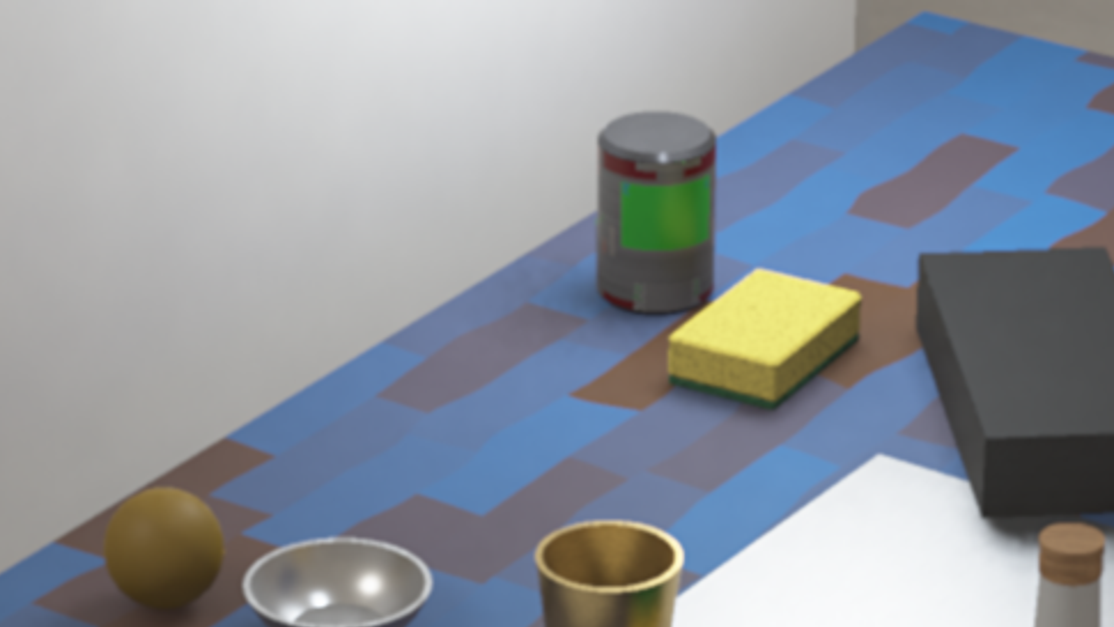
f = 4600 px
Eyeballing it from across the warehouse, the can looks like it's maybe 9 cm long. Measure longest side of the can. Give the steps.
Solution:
Distance from the camera: about 285.7 cm
Endpoints: (656, 111), (656, 313)
Span in pixels = 313 - 111 = 202 px
Real span = distance from the camera * span in pixels / focal length = 285.7 * 202 / 4600 = 12.5 cm
